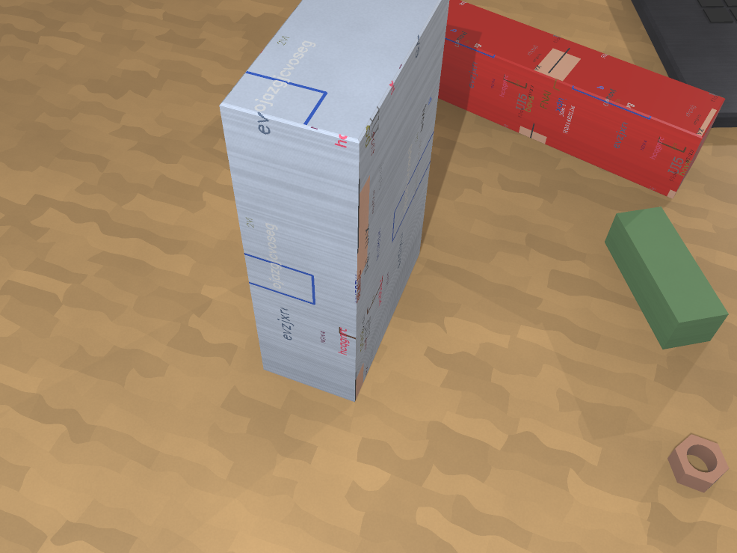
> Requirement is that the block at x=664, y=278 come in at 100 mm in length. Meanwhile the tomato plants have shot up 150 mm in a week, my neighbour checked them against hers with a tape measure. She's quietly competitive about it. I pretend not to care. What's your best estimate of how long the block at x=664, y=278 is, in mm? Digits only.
74
